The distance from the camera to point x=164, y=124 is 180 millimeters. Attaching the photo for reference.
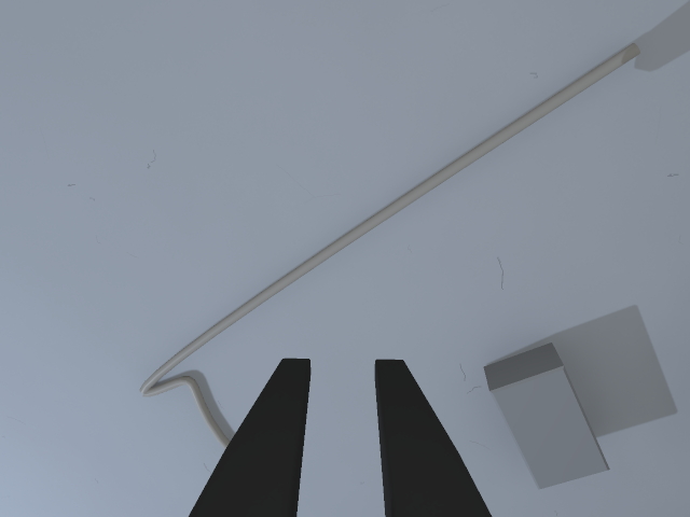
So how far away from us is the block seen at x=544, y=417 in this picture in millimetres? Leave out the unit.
180
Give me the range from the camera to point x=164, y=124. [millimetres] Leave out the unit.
180
